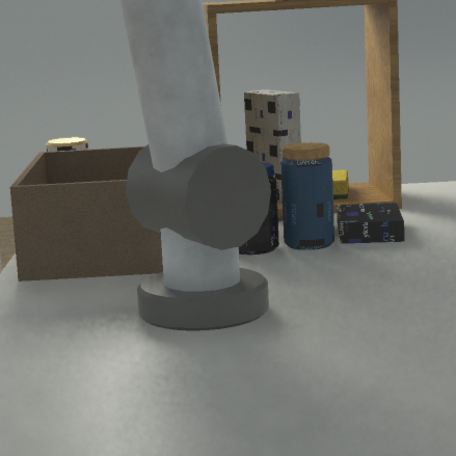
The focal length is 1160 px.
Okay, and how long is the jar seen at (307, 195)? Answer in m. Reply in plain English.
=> Around 0.14 m long.
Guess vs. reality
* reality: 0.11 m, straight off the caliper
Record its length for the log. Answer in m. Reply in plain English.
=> 0.11 m.
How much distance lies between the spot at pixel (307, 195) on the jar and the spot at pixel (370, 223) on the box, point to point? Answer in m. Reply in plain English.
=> 0.08 m
